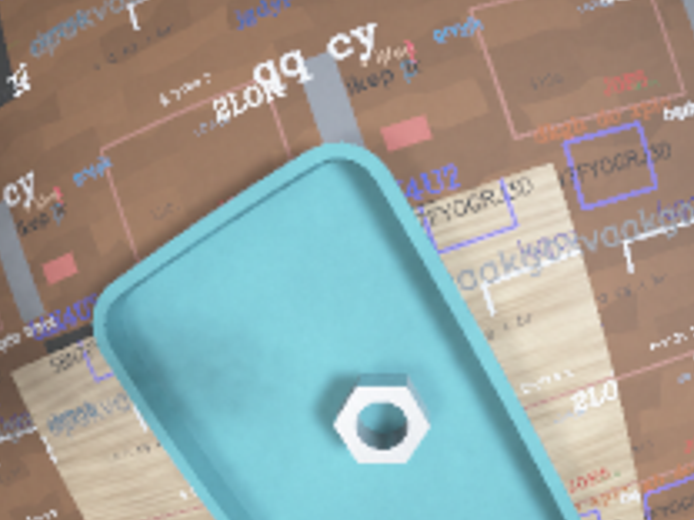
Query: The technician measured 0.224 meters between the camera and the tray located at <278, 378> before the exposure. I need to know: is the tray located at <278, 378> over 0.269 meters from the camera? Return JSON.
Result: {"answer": false}
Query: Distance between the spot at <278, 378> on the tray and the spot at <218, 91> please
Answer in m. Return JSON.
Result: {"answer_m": 0.112}
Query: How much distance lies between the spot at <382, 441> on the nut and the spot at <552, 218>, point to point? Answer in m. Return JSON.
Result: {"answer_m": 0.104}
